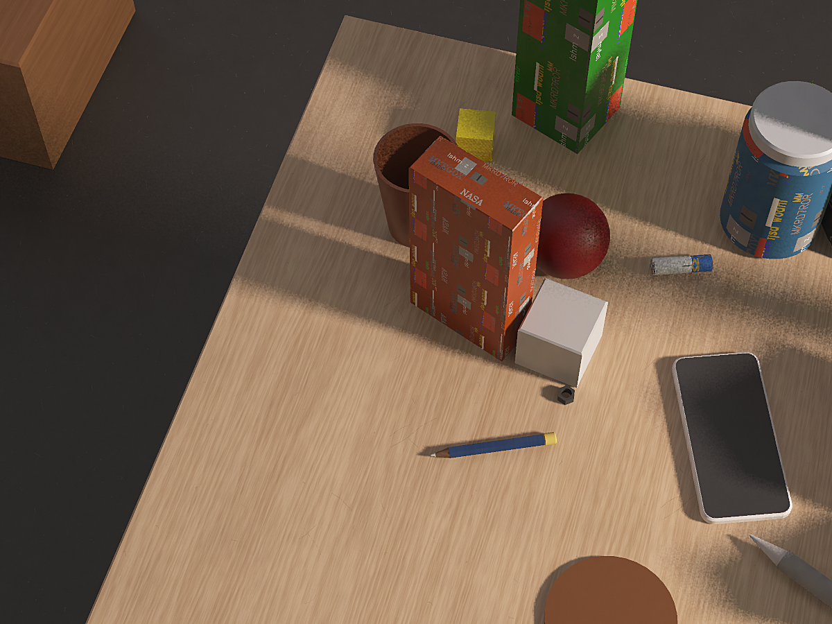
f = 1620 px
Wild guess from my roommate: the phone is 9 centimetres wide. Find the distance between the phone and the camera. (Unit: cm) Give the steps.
Physical span ≈ 7.1 cm
Edge pixels: (687, 446), (774, 429)
Span in the image = √((774 − 687)² + (446 − 429)²) = 89 px
Distance from the camera = focal length × physical span / span in the image = 1620 × 7.1 / 89 = 129.2 cm
